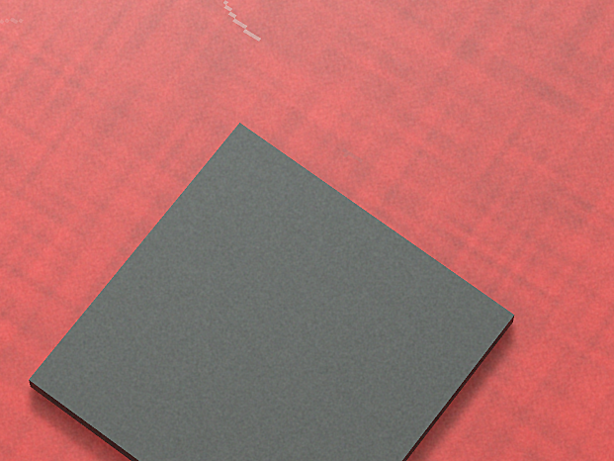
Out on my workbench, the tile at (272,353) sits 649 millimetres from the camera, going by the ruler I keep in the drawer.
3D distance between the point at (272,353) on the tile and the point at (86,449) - 43 millimetres
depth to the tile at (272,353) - 649 millimetres
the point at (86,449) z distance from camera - 647 millimetres
